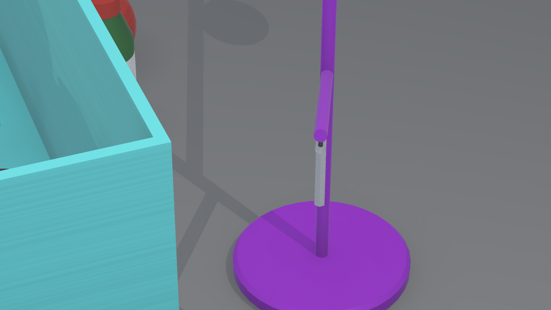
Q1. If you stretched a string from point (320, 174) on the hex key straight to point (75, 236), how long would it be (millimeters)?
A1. 146

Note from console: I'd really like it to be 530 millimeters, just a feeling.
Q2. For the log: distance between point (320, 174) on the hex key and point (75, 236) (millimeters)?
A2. 146

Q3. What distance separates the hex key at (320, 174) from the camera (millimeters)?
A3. 833

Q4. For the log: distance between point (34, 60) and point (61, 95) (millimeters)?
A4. 90

